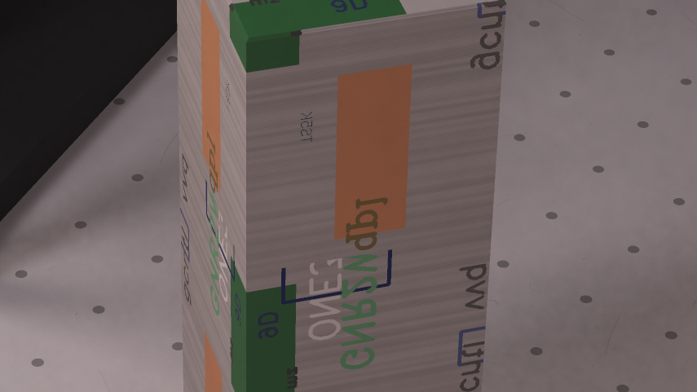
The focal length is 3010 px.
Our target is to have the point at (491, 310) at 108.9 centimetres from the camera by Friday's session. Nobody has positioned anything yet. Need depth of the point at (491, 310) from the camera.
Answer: 97.6 centimetres
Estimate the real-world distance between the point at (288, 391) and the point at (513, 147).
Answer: 25.4 centimetres
